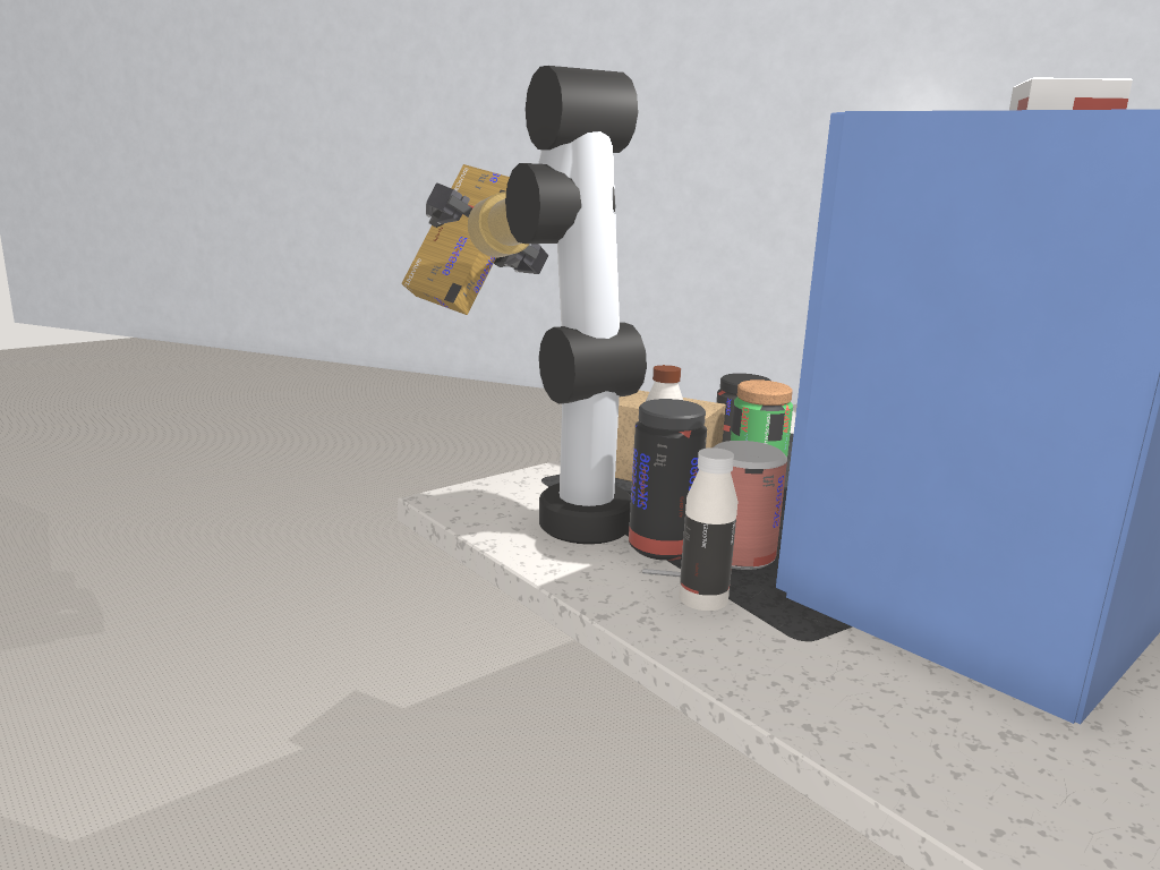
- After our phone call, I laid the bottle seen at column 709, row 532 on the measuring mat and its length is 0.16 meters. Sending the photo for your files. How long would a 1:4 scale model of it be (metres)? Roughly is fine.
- 0.04 meters
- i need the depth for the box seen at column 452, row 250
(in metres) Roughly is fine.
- 1.22 meters
